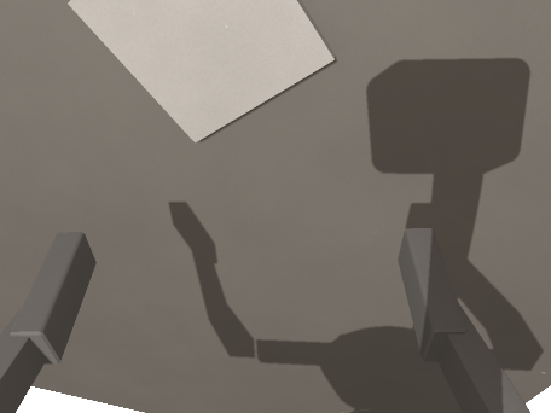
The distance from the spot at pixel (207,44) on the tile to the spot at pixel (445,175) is 8.9 centimetres.
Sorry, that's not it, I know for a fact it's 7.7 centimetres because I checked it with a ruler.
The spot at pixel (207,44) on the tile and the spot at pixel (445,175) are 7.7 centimetres apart.
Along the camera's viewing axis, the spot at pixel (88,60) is 13.1 centimetres out.
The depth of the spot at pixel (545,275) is 16.5 centimetres.
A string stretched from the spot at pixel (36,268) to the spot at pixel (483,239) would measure 16.9 centimetres.
